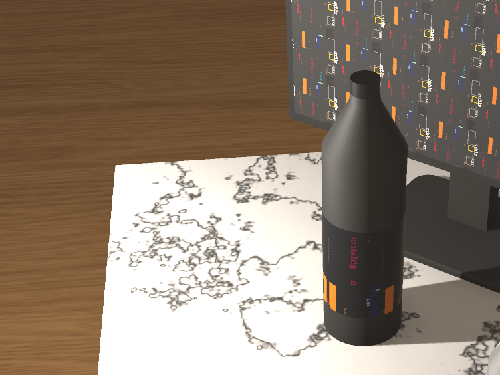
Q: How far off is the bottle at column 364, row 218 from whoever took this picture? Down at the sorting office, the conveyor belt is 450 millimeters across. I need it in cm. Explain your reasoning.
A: True span ≈ 8.5 cm
Endpoints: (322, 208), (405, 208)
Apparent span = 405 − 322 = 83 px
Focal length ≈ 1150 px
Distance = focal length × true span ÷ apparent span = 1150 × 8.5 ÷ 83 = 117.8 cm
